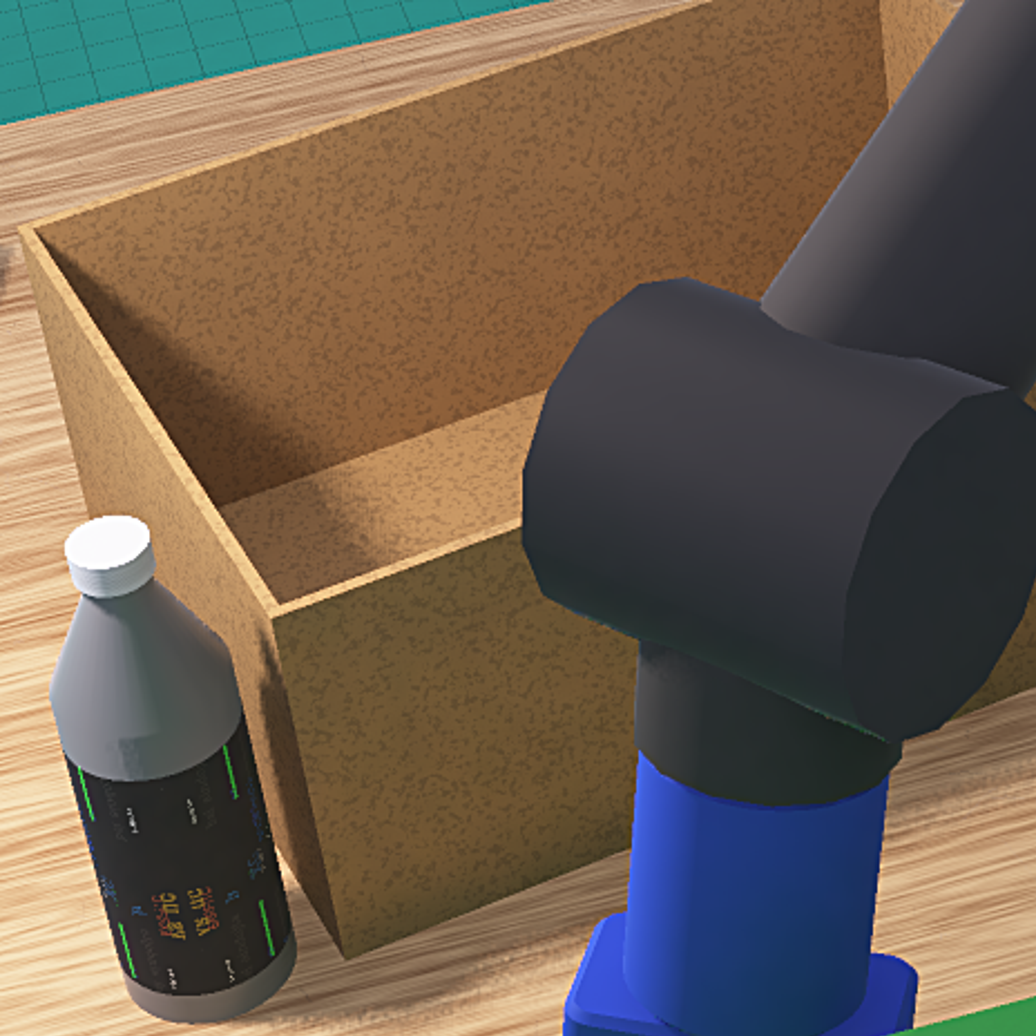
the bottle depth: 1.48 metres
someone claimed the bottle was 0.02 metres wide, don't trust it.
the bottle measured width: 0.07 metres
